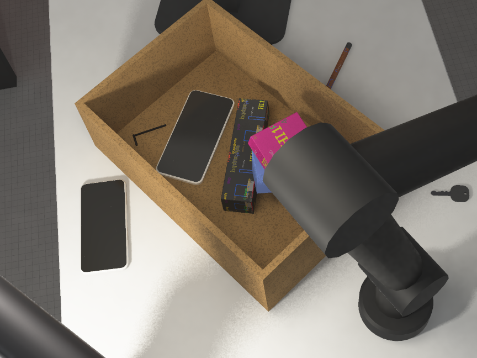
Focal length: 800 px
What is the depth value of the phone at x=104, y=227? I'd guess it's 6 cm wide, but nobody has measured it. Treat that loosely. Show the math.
Real size ~ 7.0 cm
Edges: (80, 227), (127, 226)
Size in the image = sqrt((127 - 80)**2 + (227 - 226)**2) = 47 px
Depth = focal length * real size / size in the image = 800 * 7.0 / 47 = 119.1 cm
